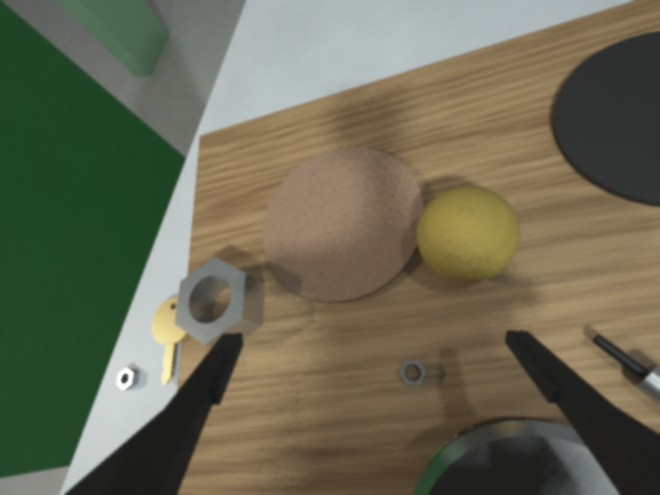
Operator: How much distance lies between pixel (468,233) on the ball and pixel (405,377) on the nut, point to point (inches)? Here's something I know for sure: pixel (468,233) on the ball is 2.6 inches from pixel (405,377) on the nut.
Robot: 2.6 inches
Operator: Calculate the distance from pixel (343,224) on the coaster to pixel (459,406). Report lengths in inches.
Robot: 3.9 inches
